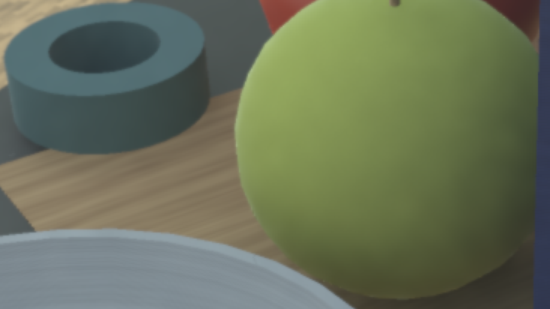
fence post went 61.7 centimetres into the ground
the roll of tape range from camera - 45 centimetres
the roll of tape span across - 5.5 centimetres
